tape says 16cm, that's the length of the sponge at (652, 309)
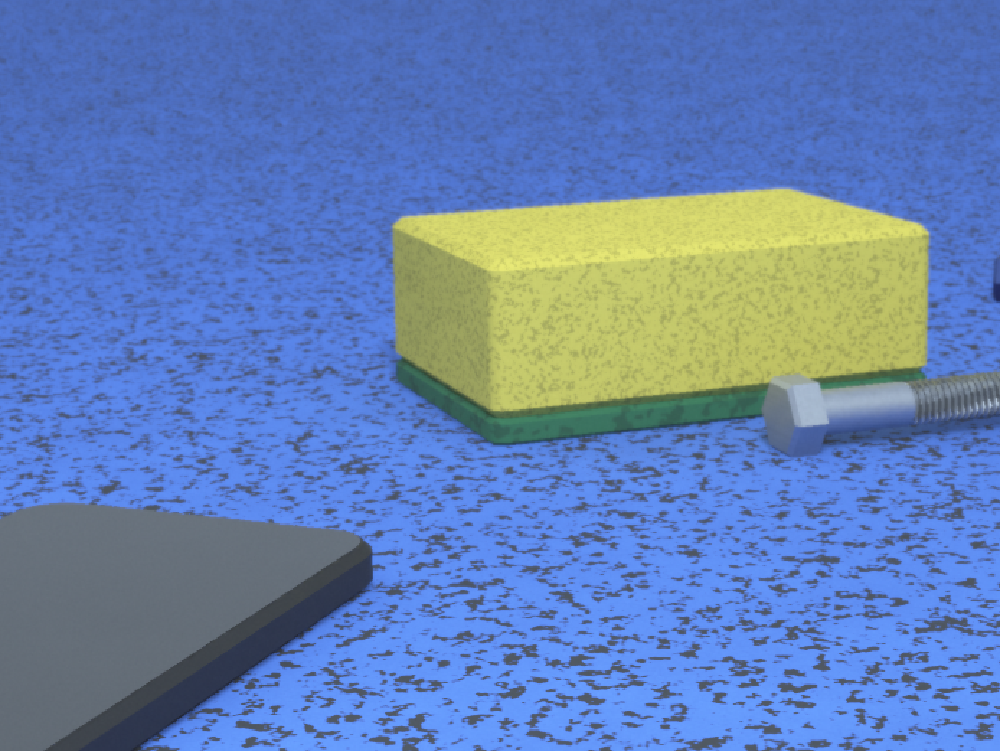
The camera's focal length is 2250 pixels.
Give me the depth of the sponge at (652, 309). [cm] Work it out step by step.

Real span ≈ 16.0 cm (your figure)
Edges: (395, 335), (926, 296)
Span in the image = √((926 − 395)² + (335 − 296)²) = 532 px
Distance = focal length × real span / span in the image = 2250 × 16.0 / 532 = 67.7 cm
